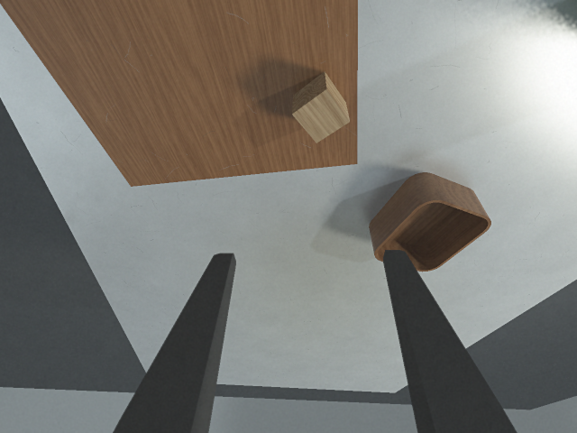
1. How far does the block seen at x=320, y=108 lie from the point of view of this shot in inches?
7.8
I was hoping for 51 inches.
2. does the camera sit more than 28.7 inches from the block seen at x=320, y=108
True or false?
false
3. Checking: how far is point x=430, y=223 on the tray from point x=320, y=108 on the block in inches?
7.5
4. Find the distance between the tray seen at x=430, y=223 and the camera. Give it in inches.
12.3
